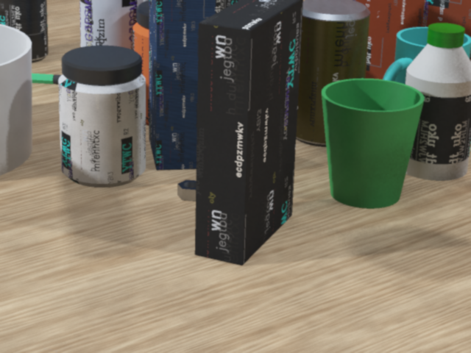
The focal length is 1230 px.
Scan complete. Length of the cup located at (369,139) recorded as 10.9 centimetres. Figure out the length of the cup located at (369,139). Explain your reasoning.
Physical span = 10.9 cm (as stated)
No estimate is needed, so the answer is 10.9 cm.
